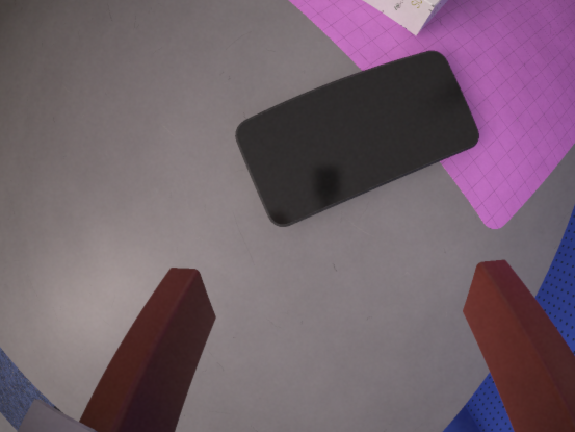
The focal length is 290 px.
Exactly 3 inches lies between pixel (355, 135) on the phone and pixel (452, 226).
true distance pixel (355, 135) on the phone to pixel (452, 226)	3 inches.
